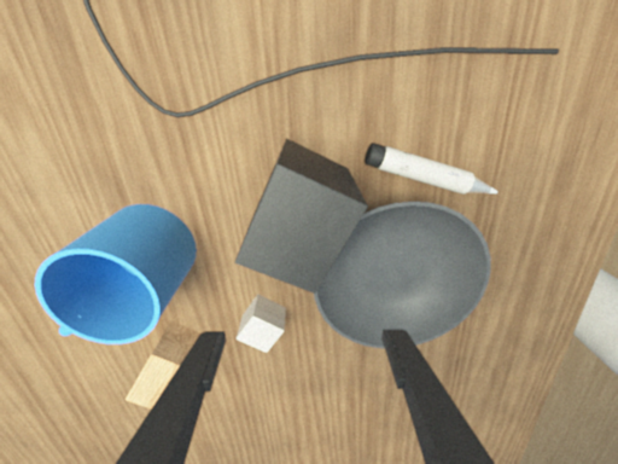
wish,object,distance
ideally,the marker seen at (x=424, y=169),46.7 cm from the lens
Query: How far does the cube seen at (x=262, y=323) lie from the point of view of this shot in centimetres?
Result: About 27.1 cm
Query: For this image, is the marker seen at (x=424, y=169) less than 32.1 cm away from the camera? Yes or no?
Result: Yes
